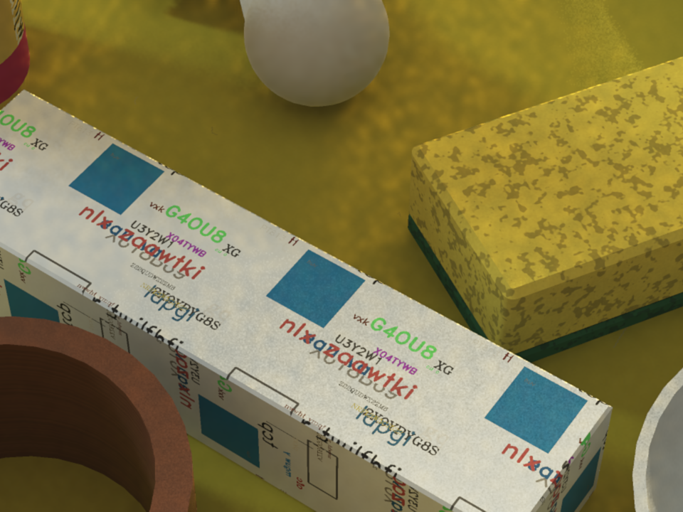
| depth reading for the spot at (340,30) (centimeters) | 53 |
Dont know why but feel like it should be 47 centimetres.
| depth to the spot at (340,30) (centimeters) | 53 |
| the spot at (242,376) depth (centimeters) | 46 |
